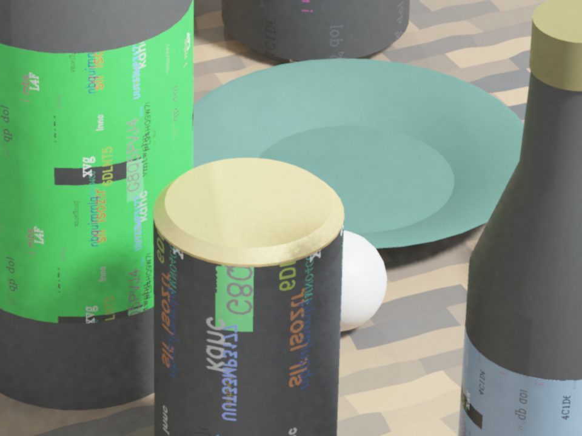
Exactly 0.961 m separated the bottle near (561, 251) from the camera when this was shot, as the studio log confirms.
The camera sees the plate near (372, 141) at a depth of 1.312 m.
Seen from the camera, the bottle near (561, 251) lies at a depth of 0.961 m.
